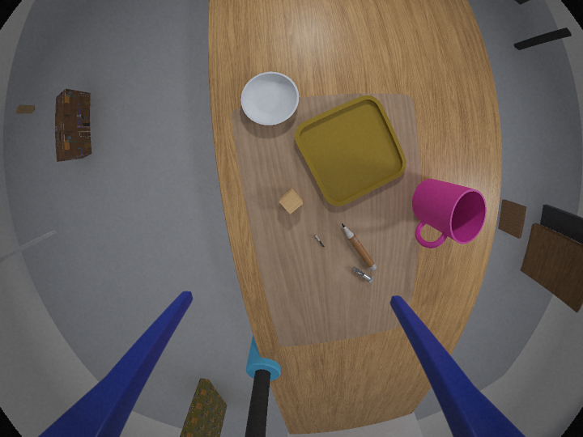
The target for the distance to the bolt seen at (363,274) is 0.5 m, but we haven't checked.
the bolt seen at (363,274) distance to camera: 0.37 m
